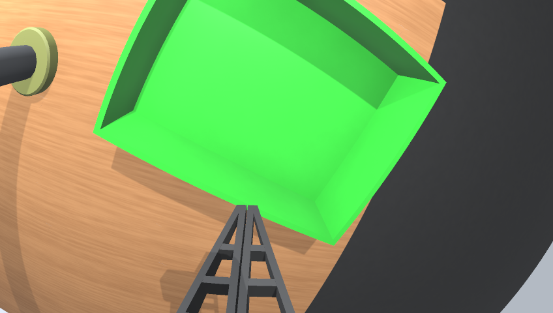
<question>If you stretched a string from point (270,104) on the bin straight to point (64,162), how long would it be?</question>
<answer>294 mm.</answer>
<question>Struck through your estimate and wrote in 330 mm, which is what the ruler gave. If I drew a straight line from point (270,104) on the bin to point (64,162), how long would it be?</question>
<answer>330 mm.</answer>
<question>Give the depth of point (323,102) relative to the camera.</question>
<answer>339 mm.</answer>
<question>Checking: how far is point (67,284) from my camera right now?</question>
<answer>413 mm.</answer>
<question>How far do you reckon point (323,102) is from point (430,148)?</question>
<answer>1437 mm.</answer>
